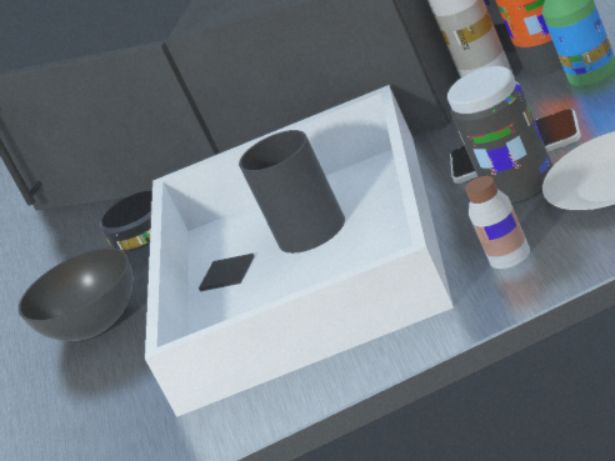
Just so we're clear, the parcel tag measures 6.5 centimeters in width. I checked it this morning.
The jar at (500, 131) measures 8 centimeters across.
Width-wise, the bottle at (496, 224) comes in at 4 centimeters.
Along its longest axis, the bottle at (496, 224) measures 10 centimeters.
